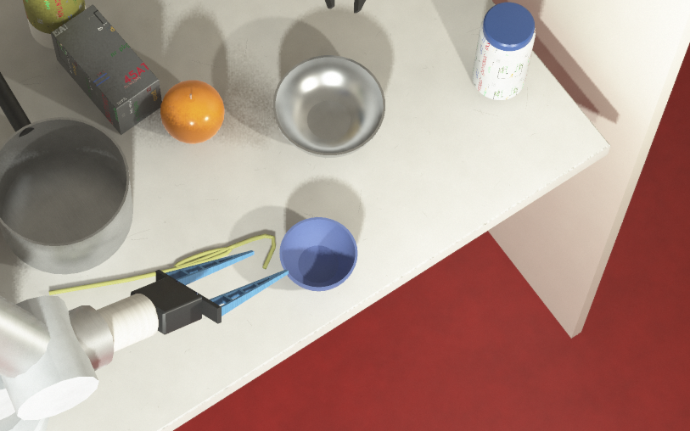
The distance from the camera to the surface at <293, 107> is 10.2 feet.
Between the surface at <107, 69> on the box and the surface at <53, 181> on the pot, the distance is 0.6 feet.
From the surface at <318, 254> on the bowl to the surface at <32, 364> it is 2 feet.
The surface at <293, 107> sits 10.2 feet from the camera.
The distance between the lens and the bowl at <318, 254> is 9.9 feet.
